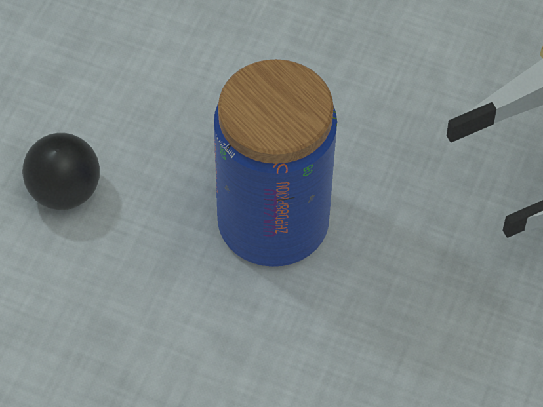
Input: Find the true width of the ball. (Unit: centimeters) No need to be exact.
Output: Somewhere near 6 centimeters.
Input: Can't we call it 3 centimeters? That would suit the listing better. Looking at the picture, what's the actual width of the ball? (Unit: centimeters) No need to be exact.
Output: 6 centimeters wide.
